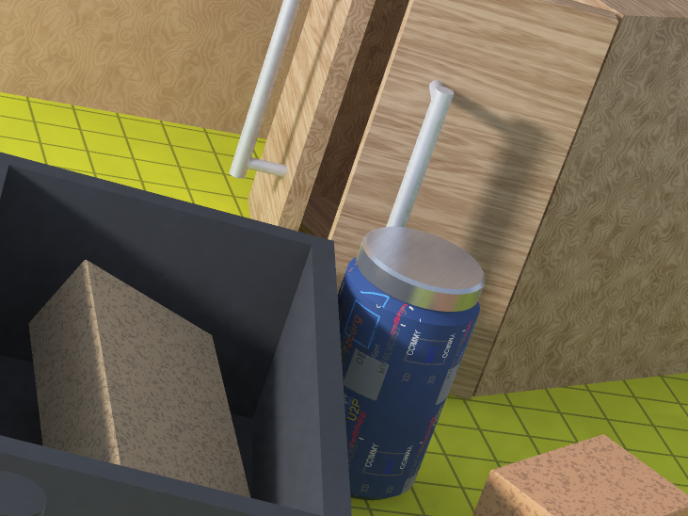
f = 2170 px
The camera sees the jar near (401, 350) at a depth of 117.1 centimetres.
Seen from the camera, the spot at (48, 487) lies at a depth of 93.6 centimetres.
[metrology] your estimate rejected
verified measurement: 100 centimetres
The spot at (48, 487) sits 100 centimetres from the camera.
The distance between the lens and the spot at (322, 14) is 151.1 centimetres.
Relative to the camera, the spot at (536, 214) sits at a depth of 139.4 centimetres.
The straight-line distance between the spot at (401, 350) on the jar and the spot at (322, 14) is 34.6 centimetres.
